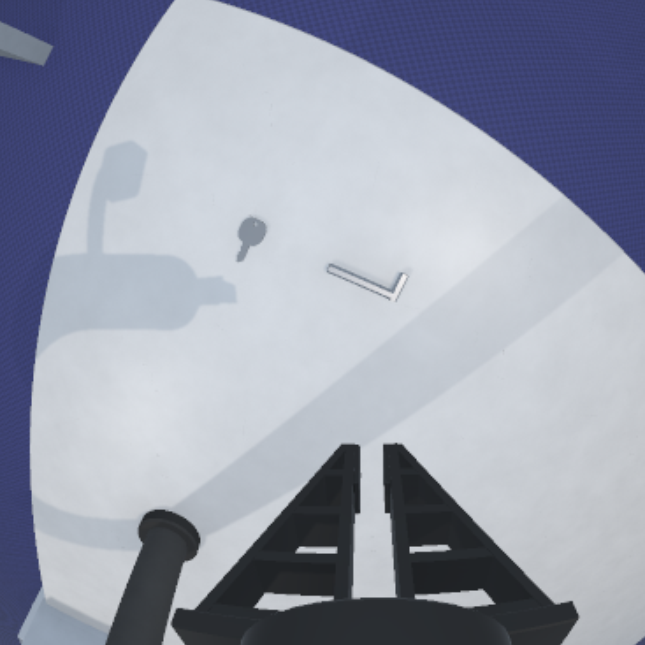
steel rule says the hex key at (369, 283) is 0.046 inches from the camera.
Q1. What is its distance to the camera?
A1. I think there's been a mix-up: it looks like 14.5 inches, not 0.046 inches.

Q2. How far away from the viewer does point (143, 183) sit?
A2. roughly 13.8 inches

